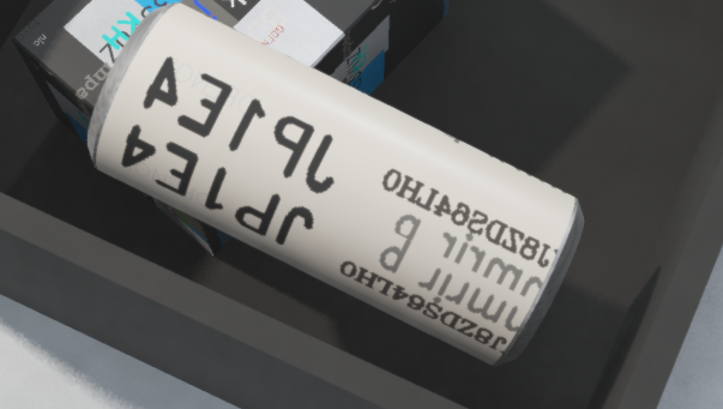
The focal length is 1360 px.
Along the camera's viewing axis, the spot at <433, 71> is 49 centimetres out.
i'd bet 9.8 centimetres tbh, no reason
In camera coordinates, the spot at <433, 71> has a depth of 49 centimetres.
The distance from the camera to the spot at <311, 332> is 45.9 centimetres.
